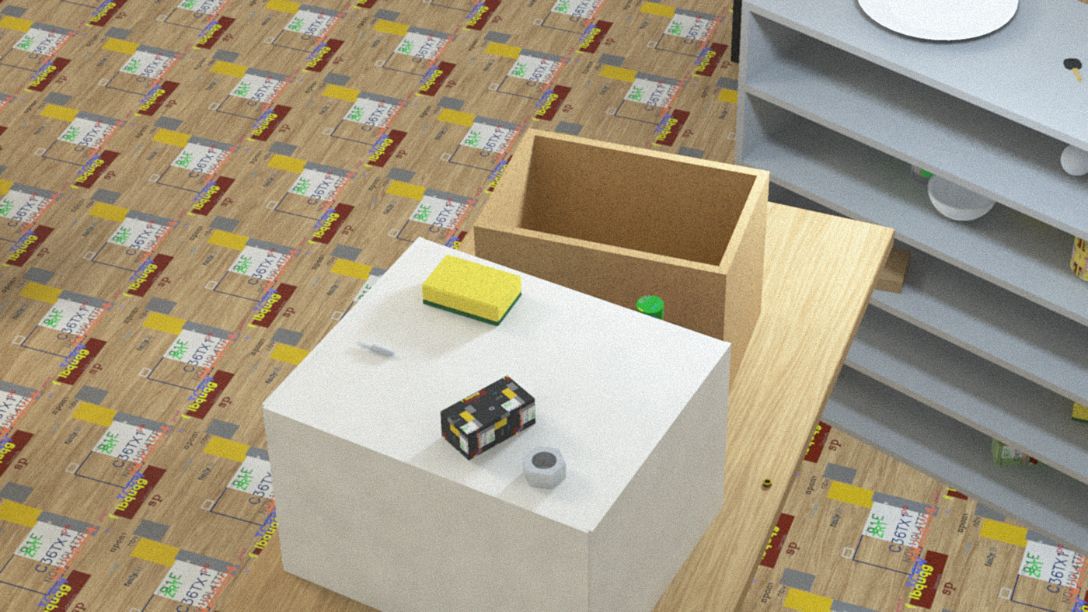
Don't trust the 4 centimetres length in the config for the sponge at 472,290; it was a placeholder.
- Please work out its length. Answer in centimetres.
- Looks like 10 centimetres.
